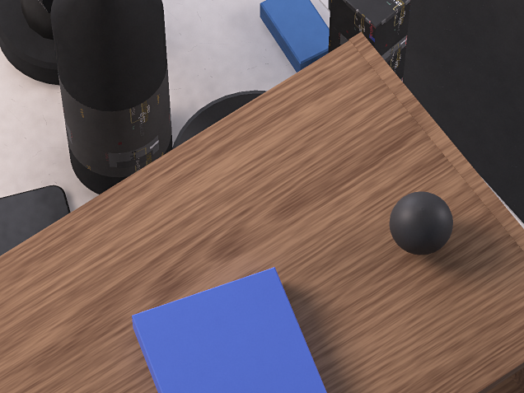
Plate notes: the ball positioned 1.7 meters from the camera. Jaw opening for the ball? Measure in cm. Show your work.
Distance = 170.0 cm (from the question)
Edges: (398, 200), (443, 245)
Size in pixels = √((443 − 398)² + (245 − 200)²) = 64 px
Focal length ≈ 2720 px
Physical size = distance × size in pixels / focal length = 170.0 × 64 / 2720 = 4.0 cm
